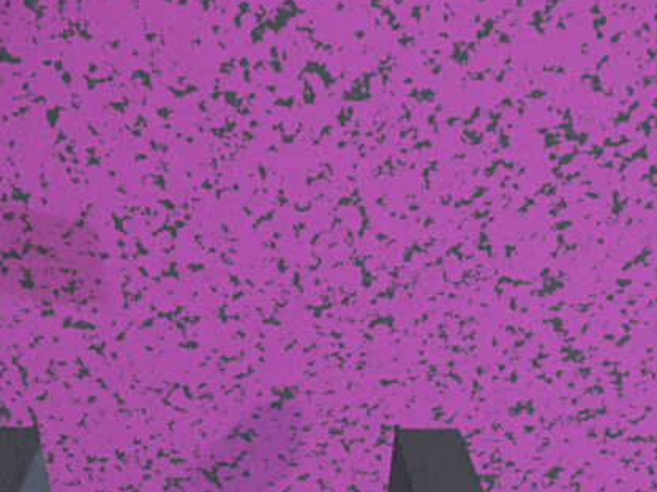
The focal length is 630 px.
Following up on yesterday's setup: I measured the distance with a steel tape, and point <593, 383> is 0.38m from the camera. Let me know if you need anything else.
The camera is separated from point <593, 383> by 0.38m.
